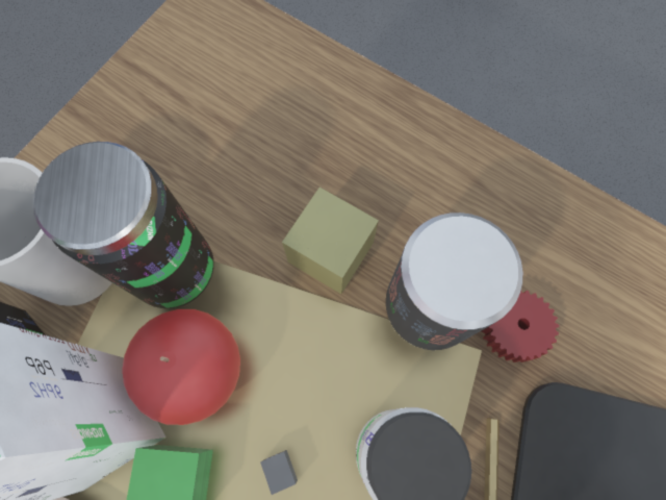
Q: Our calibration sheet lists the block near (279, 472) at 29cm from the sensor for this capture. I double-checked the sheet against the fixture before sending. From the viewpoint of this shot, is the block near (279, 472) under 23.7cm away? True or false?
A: False
